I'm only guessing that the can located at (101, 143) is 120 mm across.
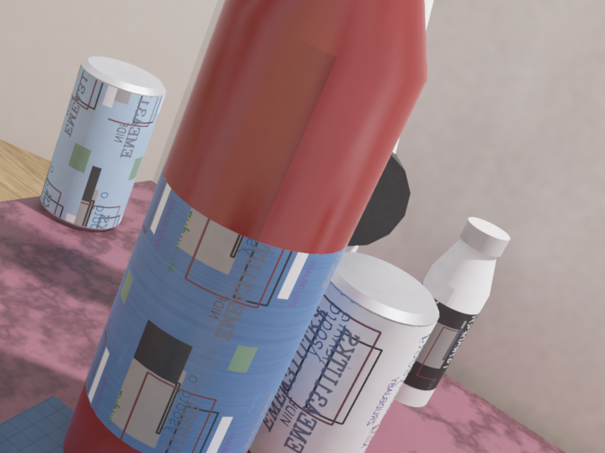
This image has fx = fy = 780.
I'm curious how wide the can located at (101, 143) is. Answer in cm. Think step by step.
Depth ~ 59.3 cm
Opposite edges: (60, 131), (142, 158)
Size in pixels = sqrt((142 - 60)**2 + (158 - 131)**2) = 86 px
Physical size = depth * size in pixels / focal length = 59.3 * 86 / 780 = 6.5 cm
